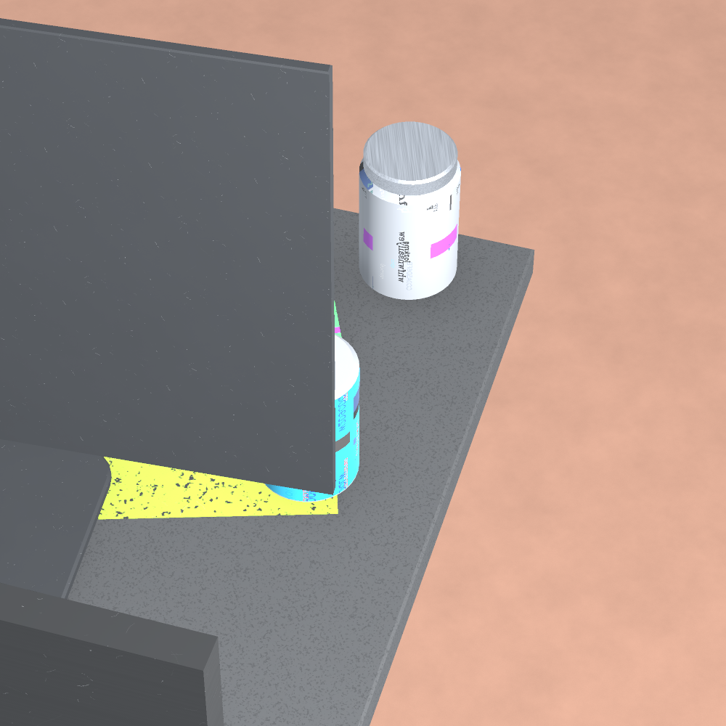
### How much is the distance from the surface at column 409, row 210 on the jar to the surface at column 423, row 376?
0.13 m

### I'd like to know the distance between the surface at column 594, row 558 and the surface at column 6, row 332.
1.14 m

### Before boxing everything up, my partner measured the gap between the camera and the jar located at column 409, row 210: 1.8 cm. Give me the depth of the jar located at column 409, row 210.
That 1.8 cm doesn't fit this picture. I'd estimate 1.78 m.

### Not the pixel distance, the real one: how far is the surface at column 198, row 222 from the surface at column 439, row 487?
0.38 m

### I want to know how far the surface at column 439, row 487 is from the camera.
1.72 m

